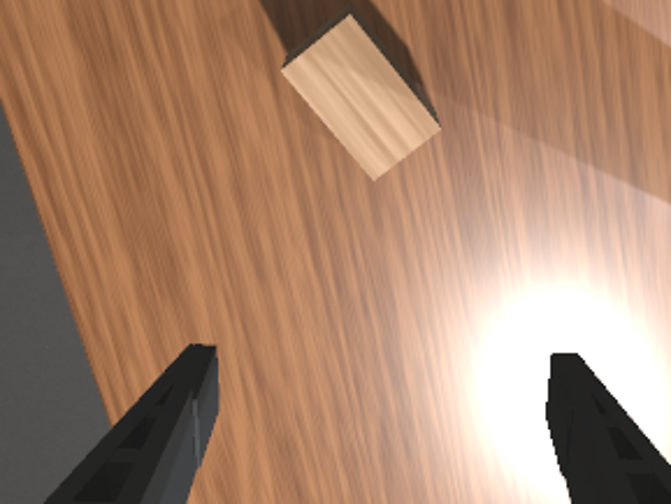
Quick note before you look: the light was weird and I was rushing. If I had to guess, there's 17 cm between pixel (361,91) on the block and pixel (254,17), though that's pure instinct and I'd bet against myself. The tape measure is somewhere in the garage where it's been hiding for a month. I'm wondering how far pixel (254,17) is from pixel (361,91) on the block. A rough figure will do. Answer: ~7 cm
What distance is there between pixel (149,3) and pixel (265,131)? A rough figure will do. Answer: ~8 cm
